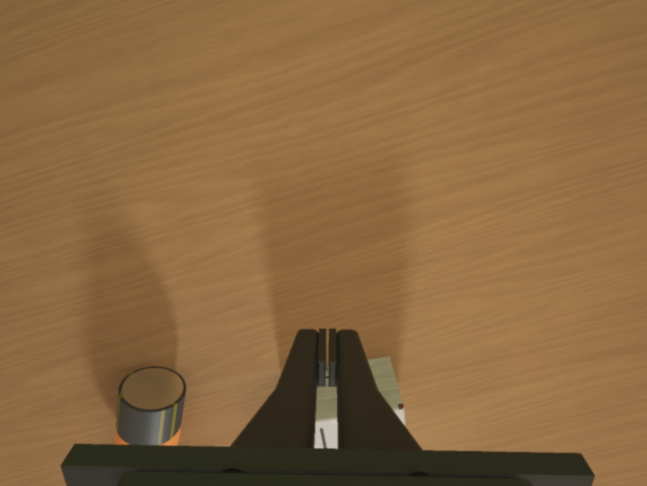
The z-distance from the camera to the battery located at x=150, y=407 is 21.8 cm.
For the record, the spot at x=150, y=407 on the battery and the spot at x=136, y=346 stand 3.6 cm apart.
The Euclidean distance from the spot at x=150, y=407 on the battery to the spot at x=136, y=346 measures 3.6 cm.
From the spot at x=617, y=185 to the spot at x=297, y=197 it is 15.4 cm.
